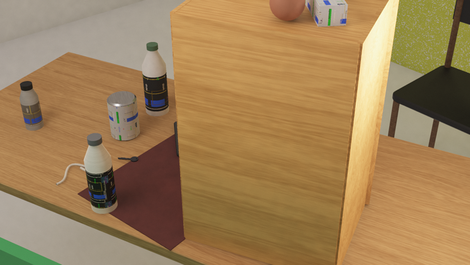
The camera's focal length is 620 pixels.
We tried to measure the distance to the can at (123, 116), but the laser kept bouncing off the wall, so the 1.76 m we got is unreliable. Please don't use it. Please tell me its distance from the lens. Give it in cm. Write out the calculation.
Actual span ≈ 12.6 cm
Edges: (120, 91), (126, 140)
Span in the image = √((126 - 120)² + (140 - 91)²) = 49 px
Distance from the camera = focal length × actual span / span in the image = 620 × 12.6 / 49 = 159.4 cm
